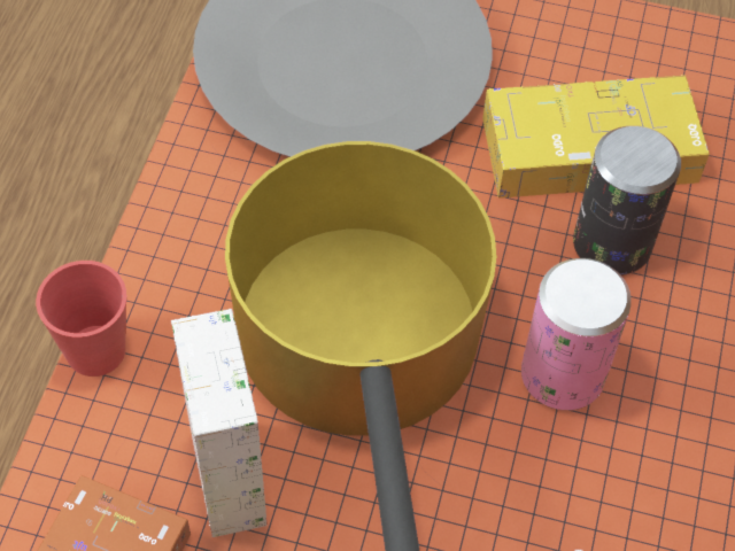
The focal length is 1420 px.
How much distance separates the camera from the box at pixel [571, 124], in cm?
120.9

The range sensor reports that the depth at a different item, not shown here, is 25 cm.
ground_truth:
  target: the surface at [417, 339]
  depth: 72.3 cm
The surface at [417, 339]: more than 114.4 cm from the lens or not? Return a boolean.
false

